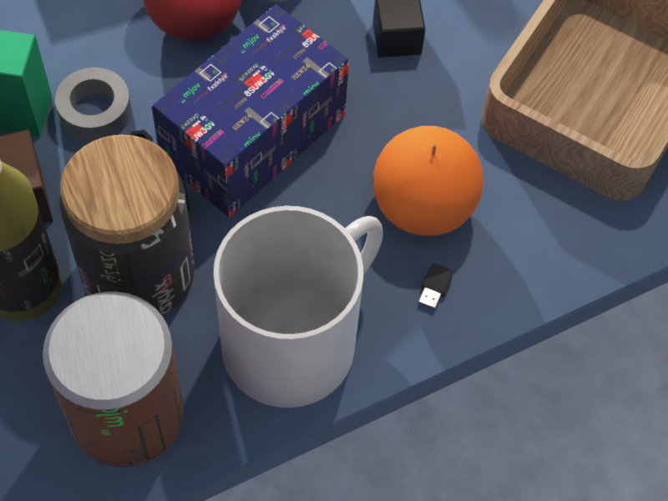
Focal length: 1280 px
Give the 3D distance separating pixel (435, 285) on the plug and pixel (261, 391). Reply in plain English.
Close to 144 mm.
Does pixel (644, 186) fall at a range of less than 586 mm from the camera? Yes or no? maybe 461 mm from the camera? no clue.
No
